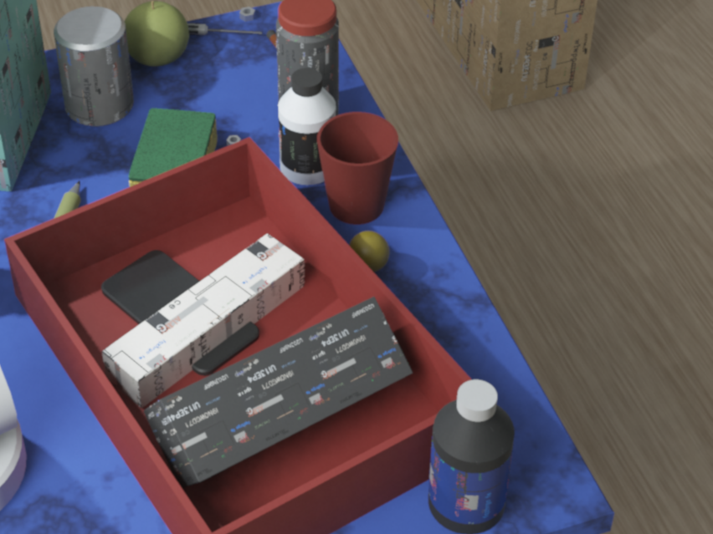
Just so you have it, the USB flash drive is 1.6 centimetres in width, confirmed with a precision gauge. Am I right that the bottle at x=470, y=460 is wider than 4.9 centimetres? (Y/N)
Y.
